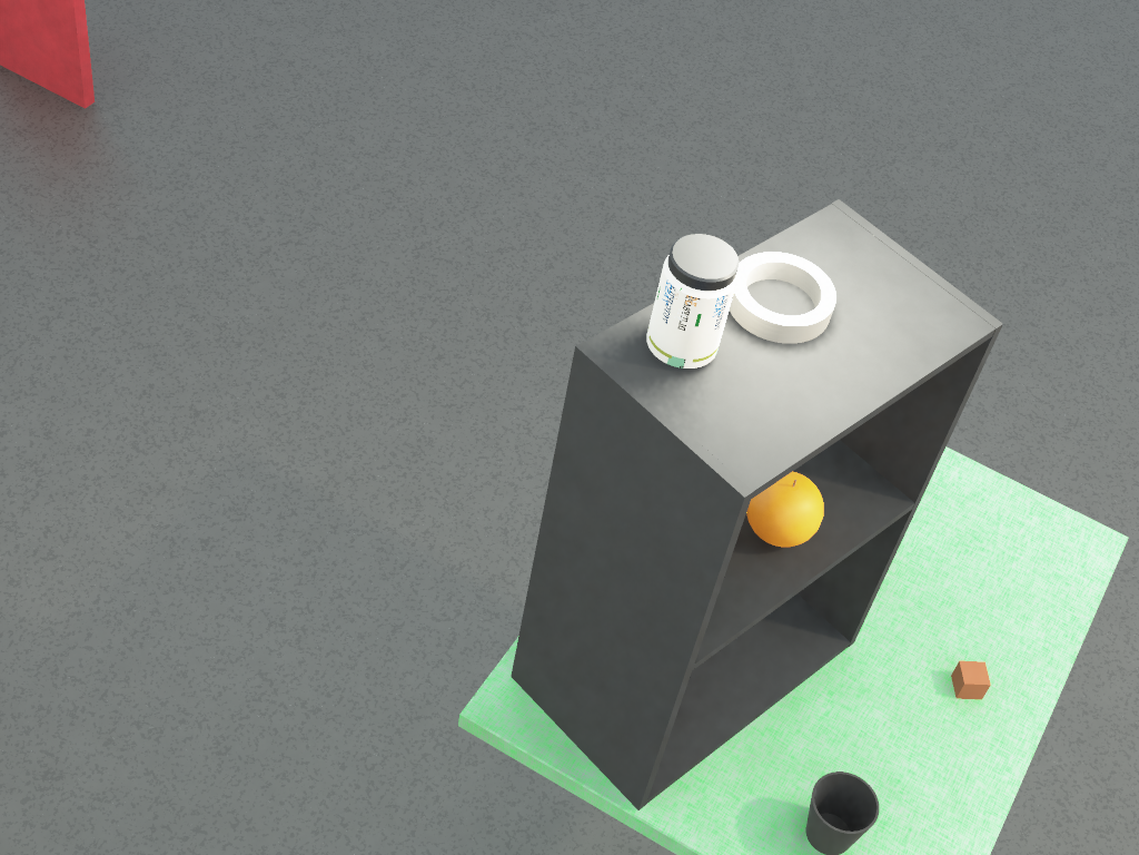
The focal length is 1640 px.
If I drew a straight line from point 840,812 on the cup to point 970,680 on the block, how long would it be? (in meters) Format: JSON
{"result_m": 0.26}

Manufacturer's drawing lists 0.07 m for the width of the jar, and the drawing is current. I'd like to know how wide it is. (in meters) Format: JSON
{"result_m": 0.07}

